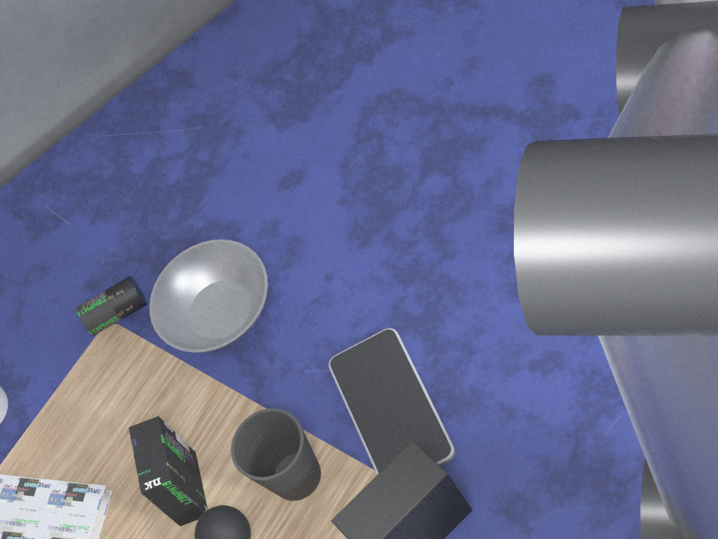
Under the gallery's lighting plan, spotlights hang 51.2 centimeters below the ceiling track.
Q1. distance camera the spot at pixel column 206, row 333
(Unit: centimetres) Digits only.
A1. 142.6

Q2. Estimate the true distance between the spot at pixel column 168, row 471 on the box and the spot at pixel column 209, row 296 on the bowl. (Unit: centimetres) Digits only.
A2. 23.1

